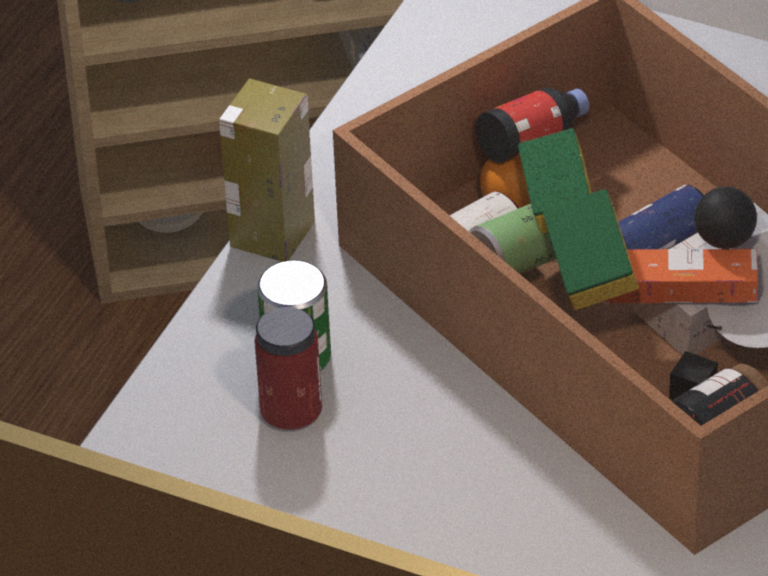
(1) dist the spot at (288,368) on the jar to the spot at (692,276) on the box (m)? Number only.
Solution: 0.44
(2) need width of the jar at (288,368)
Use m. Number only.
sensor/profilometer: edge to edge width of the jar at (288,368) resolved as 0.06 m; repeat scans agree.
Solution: 0.06
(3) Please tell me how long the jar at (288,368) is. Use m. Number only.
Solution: 0.13
